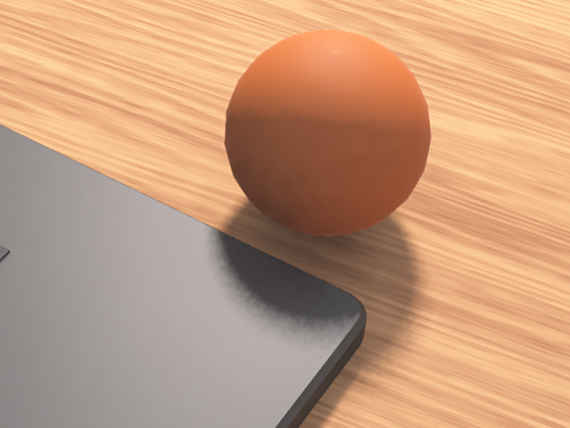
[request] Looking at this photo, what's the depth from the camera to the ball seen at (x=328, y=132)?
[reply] About 39.8 centimetres
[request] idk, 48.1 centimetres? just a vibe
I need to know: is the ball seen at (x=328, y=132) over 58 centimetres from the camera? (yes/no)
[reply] No
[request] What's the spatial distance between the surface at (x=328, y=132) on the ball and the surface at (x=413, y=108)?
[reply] About 2.9 centimetres
